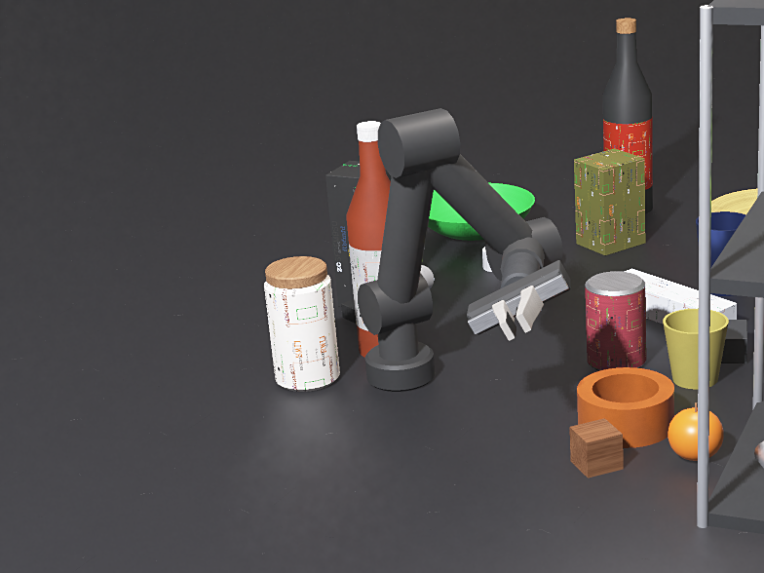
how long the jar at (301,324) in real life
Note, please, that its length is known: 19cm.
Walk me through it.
True size = 19.0 cm, as given
So the length is 19.0 cm.
